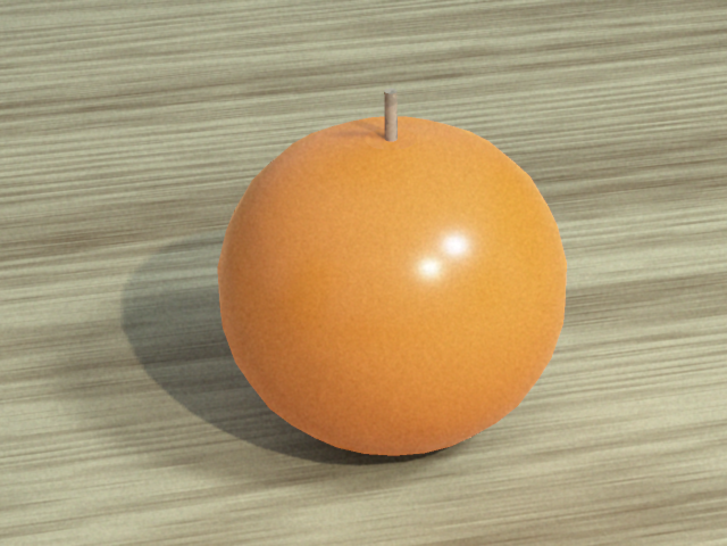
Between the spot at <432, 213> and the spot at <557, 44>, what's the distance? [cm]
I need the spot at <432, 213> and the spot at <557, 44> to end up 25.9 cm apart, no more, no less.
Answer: 23.4 cm
